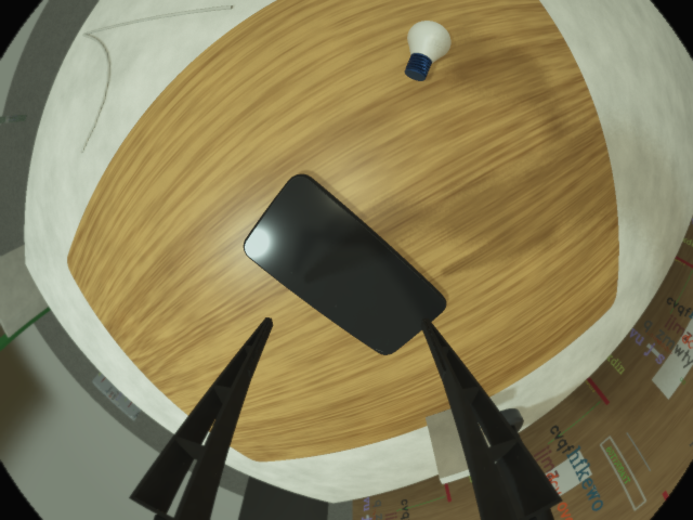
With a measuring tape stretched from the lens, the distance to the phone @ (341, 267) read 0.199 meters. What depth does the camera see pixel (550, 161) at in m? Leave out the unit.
0.168
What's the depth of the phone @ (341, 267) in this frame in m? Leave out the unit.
0.199
